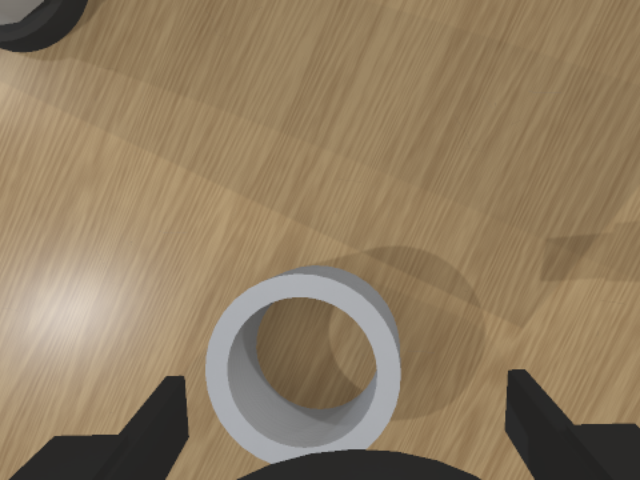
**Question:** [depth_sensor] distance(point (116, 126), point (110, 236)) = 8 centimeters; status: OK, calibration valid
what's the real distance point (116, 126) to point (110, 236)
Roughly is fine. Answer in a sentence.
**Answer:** The vector from point (116, 126) to point (110, 236) has a length of 8 centimeters.

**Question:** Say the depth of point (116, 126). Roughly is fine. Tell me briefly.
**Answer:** The scene depth at point (116, 126) is 34 centimeters.

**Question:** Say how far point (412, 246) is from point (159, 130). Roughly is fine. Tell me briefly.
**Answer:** Between point (412, 246) and point (159, 130), the distance is 20 centimeters.

